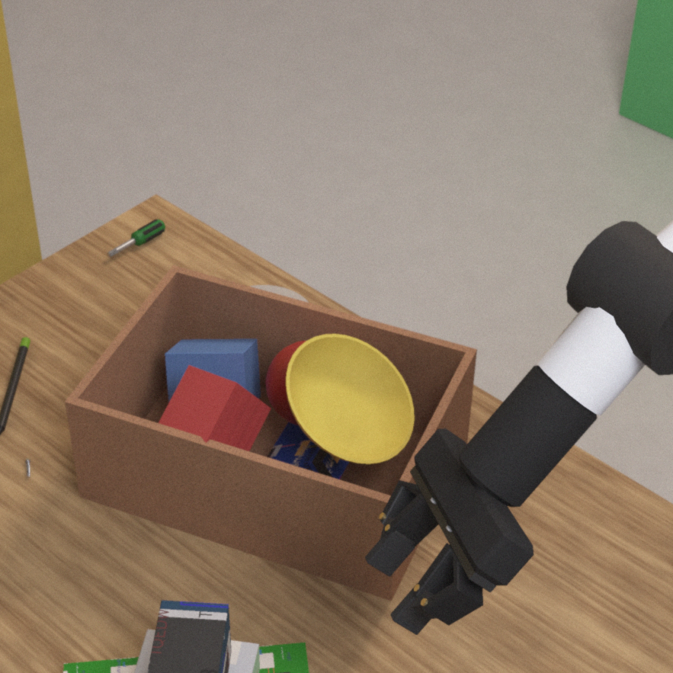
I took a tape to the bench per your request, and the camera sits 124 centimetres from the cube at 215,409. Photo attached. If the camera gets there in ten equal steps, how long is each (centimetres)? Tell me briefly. That comes to 12.4 centimetres.
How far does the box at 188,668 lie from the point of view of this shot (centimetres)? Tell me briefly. The box at 188,668 has a depth from the camera of 106.5 centimetres.
